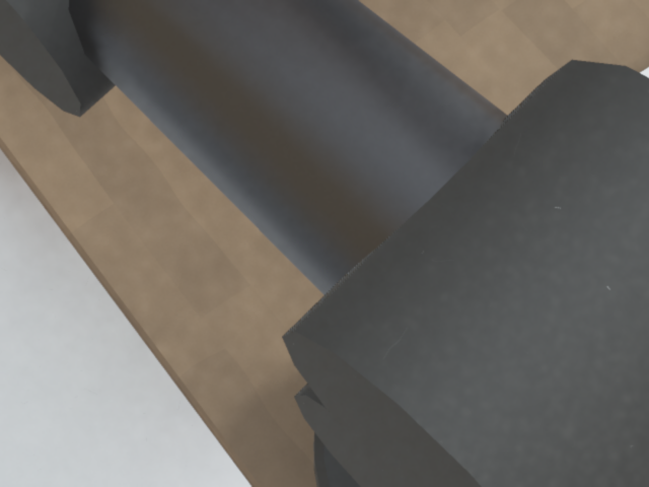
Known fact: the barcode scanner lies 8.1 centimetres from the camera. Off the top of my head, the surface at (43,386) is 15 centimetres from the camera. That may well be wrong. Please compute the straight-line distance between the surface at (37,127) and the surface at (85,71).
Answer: 15.8 centimetres
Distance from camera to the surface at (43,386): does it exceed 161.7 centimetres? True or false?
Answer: false
